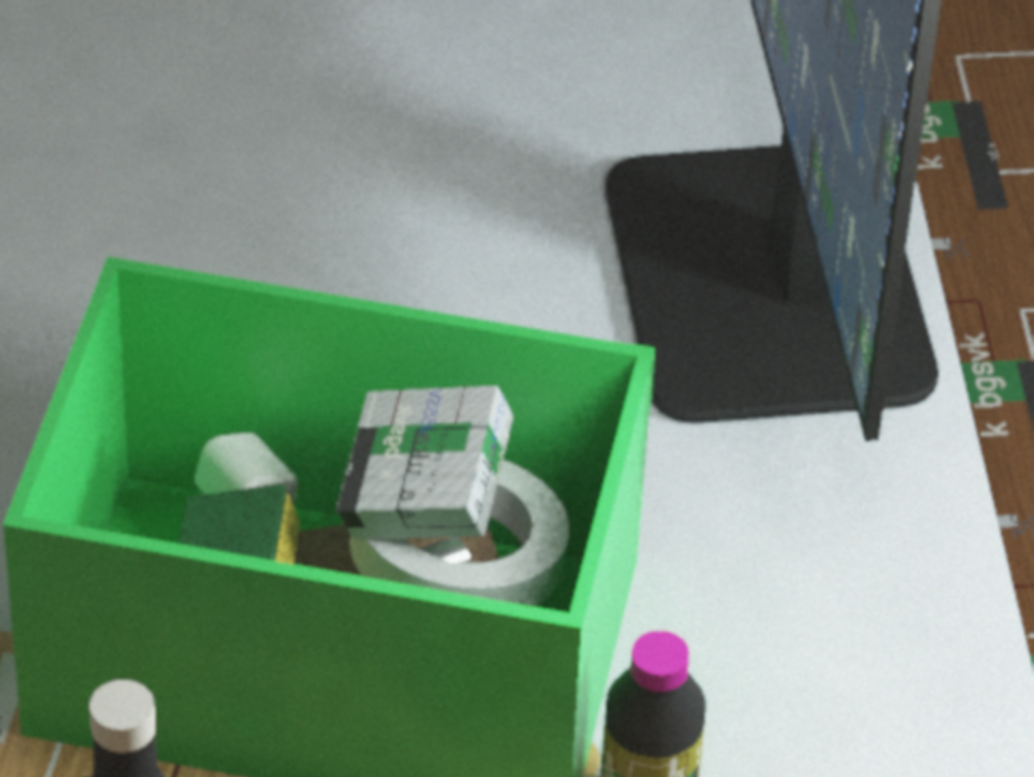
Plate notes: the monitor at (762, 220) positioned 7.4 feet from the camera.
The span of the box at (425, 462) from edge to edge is 0.2 feet.
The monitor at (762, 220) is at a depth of 7.4 feet.
